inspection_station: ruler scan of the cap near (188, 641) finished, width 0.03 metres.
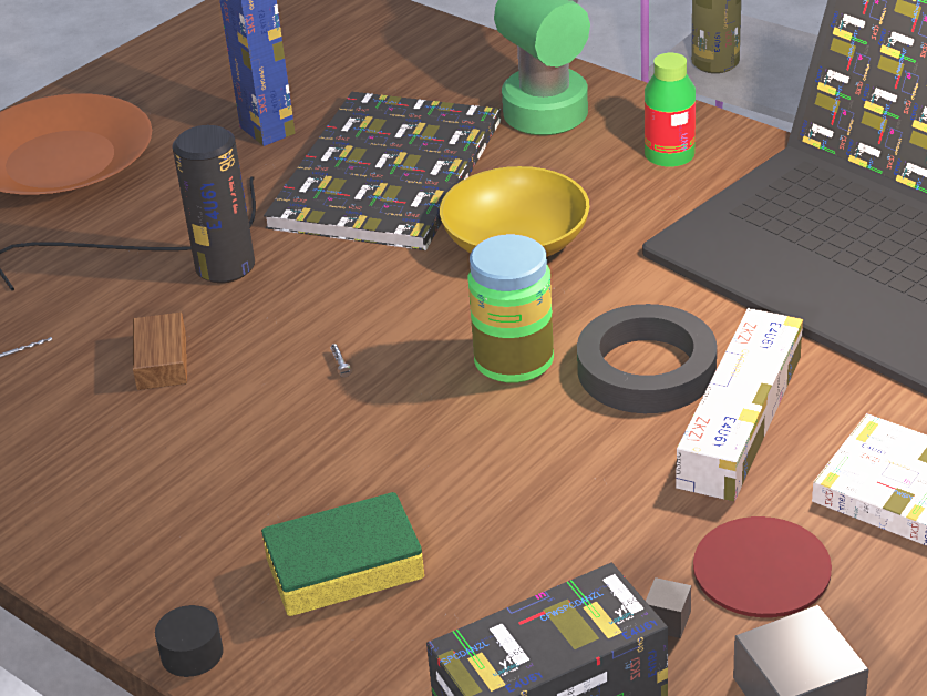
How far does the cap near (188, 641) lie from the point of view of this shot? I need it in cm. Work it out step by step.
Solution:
Real span ~ 3.0 cm (from the question)
Edge pixels: (158, 647), (219, 634)
Span in pixels = sqrt((219 - 158)**2 + (647 - 634)**2) = 62 px
Focal length ~ 1850 px
Depth = focal length * real span / span in pixels = 1850 * 3.0 / 62 = 89.5 cm
